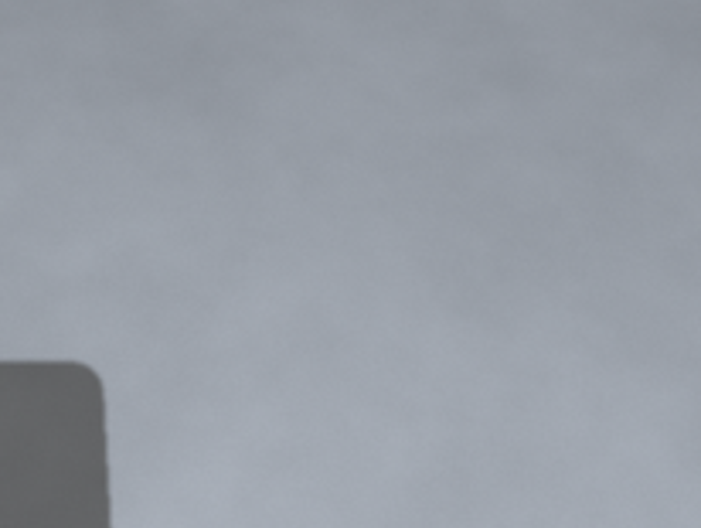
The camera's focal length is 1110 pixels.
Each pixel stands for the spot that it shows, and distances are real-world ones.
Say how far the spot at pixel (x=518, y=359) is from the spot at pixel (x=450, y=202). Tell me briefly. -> Approximately 48 mm.
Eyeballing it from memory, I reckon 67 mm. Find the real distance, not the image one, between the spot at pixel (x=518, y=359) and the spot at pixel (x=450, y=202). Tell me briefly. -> About 48 mm.
